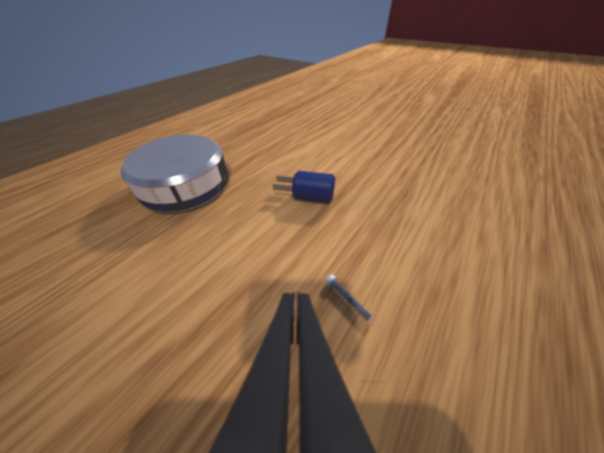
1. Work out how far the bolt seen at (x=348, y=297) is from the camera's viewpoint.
13.9 cm
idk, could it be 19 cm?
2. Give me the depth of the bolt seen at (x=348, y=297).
13.9 cm
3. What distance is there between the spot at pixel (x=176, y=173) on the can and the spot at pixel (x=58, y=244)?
10.7 cm
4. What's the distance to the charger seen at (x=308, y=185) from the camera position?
19.2 cm
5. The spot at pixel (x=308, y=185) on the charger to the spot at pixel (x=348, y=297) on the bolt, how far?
9.7 cm
